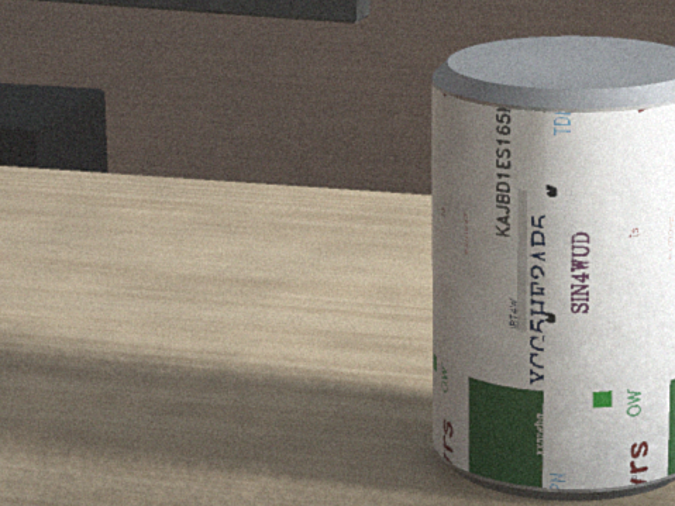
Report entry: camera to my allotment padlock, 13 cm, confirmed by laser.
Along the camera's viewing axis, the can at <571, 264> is 65 cm out.
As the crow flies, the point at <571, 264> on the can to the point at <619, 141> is 3 cm.
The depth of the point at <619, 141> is 64 cm.
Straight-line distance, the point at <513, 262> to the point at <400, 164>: 280 cm.
